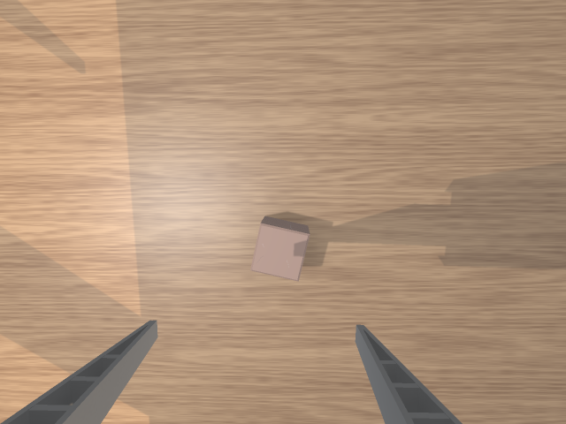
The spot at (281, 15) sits 9.6 inches from the camera.
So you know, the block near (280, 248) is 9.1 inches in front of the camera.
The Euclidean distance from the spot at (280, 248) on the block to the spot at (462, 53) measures 8.3 inches.
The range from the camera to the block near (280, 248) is 9.1 inches.
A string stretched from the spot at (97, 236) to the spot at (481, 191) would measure 13.3 inches.
